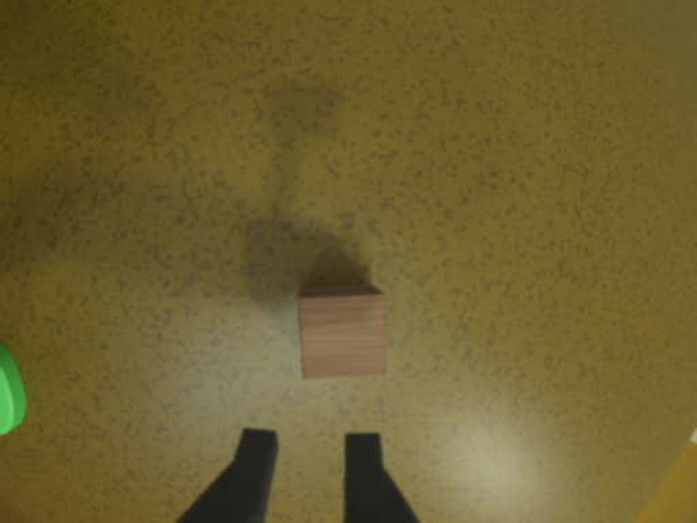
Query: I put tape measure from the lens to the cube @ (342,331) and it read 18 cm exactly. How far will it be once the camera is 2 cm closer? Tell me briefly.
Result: That would be 16 cm.
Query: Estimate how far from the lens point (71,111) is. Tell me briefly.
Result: The camera sees point (71,111) at a depth of 19.4 cm.
